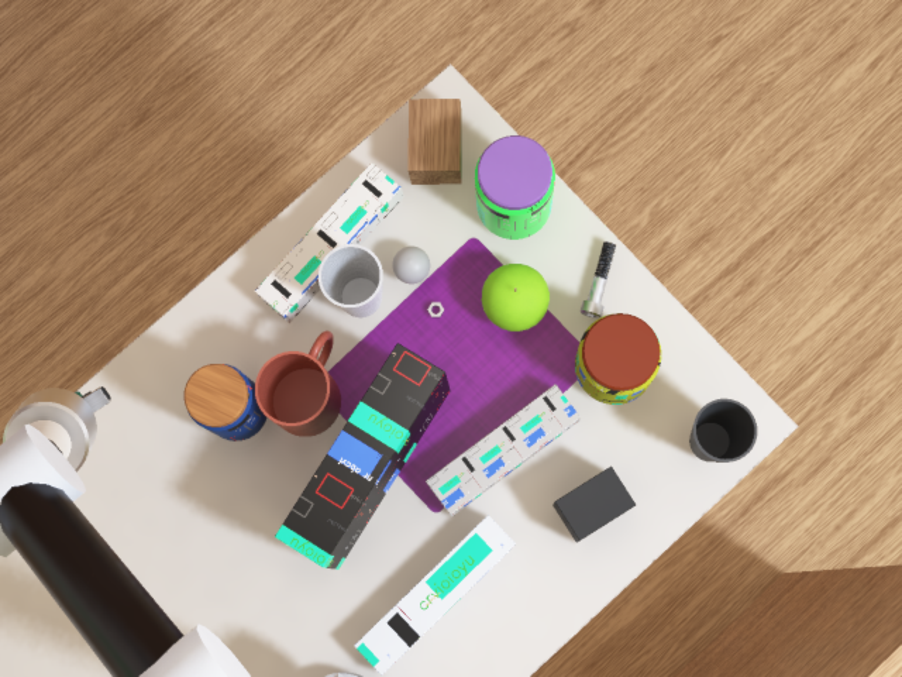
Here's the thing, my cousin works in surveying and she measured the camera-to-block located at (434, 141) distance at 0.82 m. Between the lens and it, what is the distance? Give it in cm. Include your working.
Depth = 82.0 cm (as stated)
No estimate is needed, so the answer is 82.0 cm.
